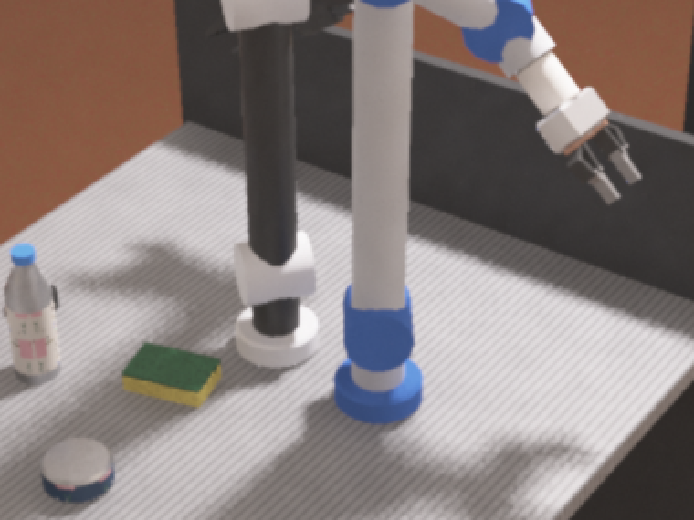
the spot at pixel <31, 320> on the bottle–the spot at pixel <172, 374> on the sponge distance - 19 cm
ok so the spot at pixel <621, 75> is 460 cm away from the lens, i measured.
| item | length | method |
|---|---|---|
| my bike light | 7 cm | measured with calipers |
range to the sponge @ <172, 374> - 232 cm
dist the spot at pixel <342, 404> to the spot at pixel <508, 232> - 45 cm
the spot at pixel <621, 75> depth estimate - 460 cm
